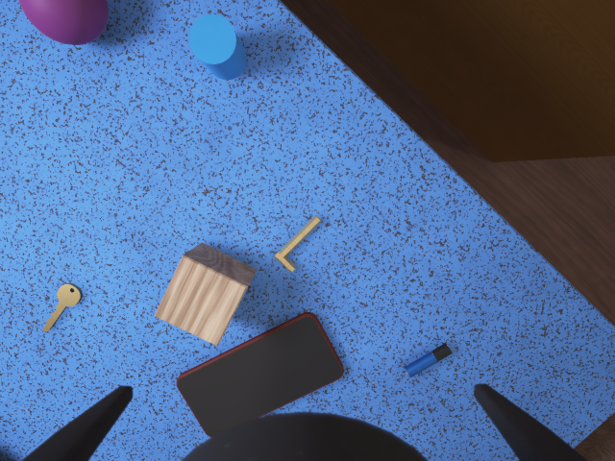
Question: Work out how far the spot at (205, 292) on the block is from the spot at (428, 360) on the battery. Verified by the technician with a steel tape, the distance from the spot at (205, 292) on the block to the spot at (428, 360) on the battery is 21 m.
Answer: 21 m can't be right. It looks like about 20.6 centimetres.

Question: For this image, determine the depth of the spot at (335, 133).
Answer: 32.2 centimetres

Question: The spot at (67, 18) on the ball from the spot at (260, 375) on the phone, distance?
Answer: 31.6 centimetres

